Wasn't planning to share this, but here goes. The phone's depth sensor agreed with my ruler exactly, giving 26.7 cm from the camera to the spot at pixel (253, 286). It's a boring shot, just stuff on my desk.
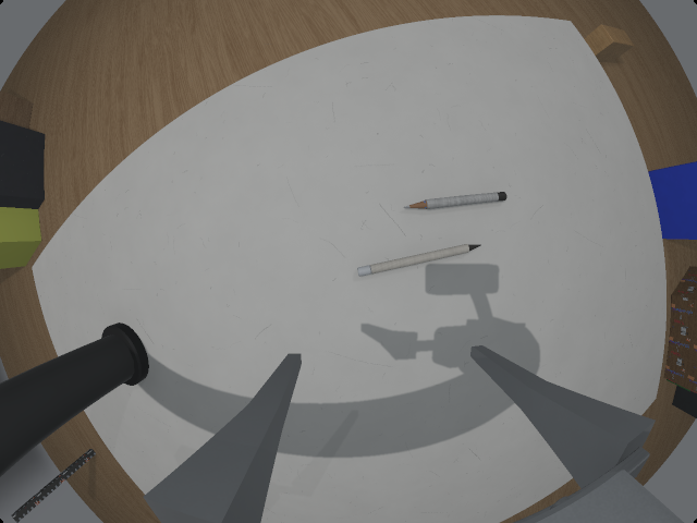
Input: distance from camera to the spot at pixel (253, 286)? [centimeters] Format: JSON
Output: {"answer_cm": 26.7}
